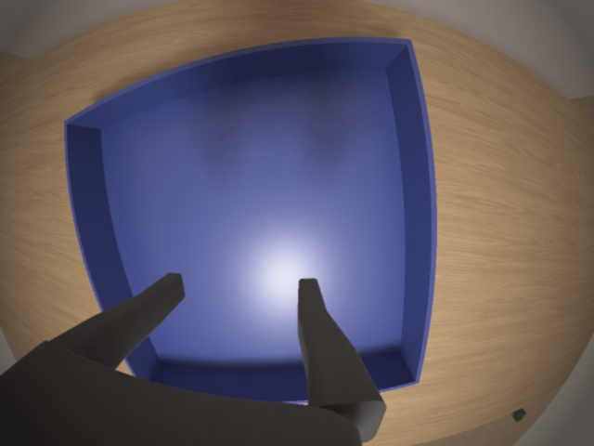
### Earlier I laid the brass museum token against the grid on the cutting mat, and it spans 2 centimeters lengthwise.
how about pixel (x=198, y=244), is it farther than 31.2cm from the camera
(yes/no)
No.

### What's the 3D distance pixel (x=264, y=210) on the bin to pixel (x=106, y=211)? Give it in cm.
18.2

